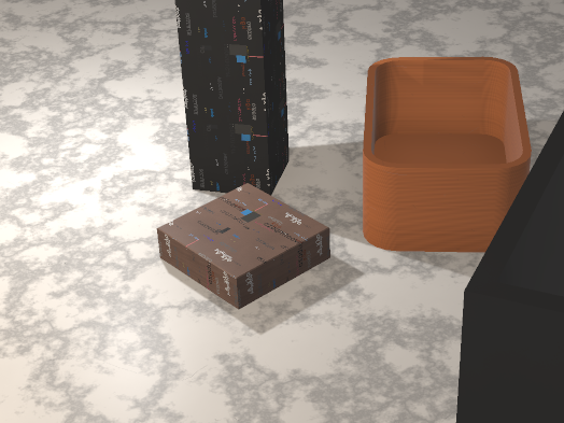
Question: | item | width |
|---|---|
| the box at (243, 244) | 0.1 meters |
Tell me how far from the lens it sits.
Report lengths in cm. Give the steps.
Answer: Physical size ≈ 10.0 cm, as given
Edges: (186, 274), (305, 215)
Size in pixels = √((305 - 186)² + (274 - 215)²) = 133 px
Focal length ≈ 1190 px
Distance = focal length · physical size / size in pixels = 1190 · 10.0 / 133 = 89.5 cm
